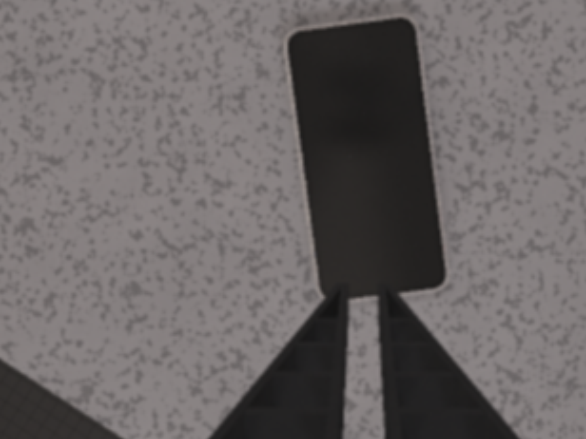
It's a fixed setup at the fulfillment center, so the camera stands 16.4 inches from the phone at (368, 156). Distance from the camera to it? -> 16.4 inches
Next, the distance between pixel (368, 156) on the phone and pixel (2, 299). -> 8.8 inches
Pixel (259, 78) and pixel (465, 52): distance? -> 4.5 inches
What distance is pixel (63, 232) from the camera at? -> 17.6 inches
